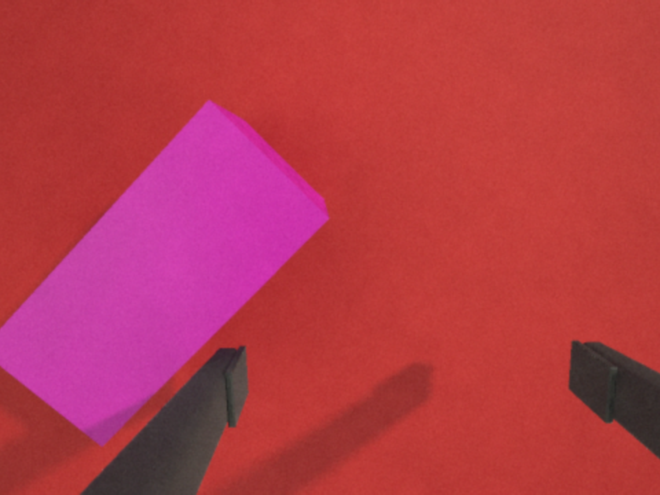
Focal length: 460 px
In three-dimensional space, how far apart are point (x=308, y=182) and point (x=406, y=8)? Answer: Roughly 6.2 centimetres.
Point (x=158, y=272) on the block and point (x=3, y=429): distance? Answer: Roughly 11.7 centimetres.
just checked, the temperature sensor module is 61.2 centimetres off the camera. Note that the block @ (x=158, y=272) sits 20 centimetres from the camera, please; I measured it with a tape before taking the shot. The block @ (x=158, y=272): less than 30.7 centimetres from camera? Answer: Yep.
